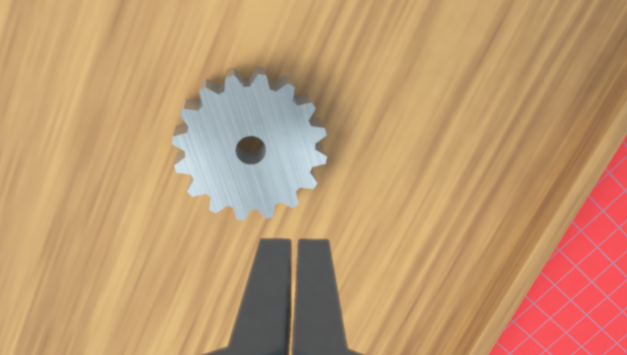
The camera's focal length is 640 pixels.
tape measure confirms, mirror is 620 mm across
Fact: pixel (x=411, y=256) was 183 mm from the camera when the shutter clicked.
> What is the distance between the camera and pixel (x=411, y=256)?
183 mm
